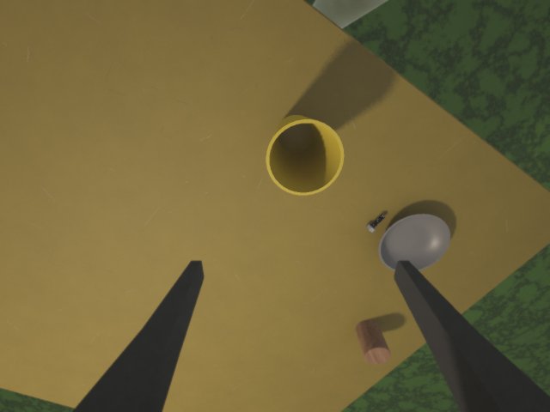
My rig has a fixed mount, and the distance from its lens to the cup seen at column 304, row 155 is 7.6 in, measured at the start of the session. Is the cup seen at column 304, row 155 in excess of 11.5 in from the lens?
Nope
